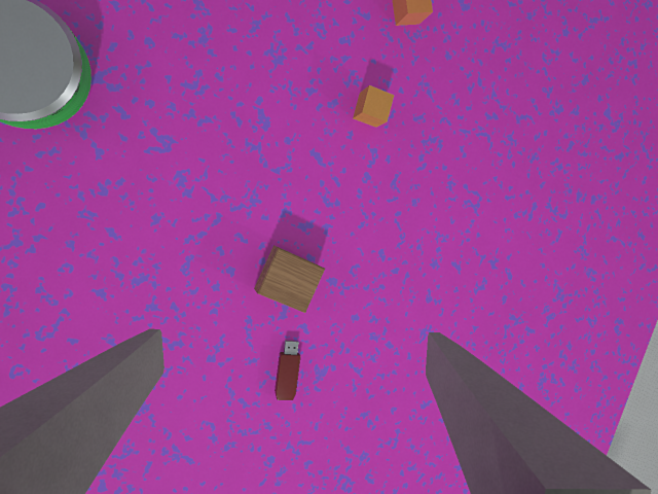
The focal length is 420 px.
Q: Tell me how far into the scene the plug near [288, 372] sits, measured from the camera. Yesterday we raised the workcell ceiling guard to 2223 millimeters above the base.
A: 376 millimeters.
